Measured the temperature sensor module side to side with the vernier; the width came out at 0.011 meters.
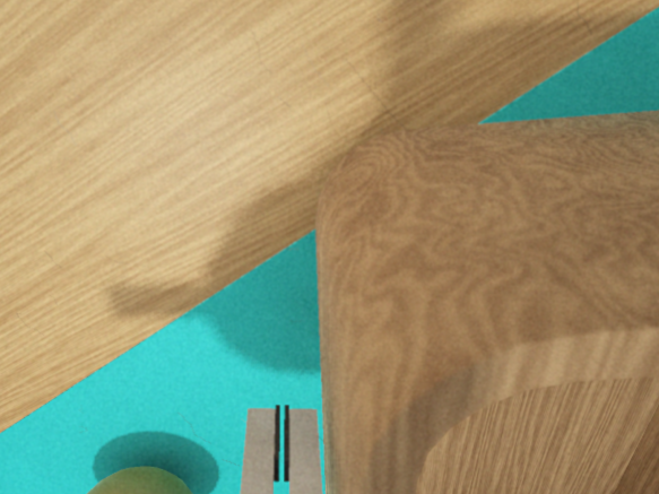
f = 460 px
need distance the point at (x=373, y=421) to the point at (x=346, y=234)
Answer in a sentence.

Between the point at (x=373, y=421) and the point at (x=346, y=234), the distance is 0.045 meters.

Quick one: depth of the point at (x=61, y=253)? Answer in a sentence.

The distance from the camera to the point at (x=61, y=253) is 0.135 meters.

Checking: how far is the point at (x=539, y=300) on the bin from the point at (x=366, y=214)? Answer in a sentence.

The Euclidean distance from the point at (x=539, y=300) on the bin to the point at (x=366, y=214) measures 0.044 meters.

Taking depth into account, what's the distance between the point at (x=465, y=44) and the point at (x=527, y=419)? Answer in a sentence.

The distance from the point at (x=465, y=44) to the point at (x=527, y=419) is 0.143 meters.

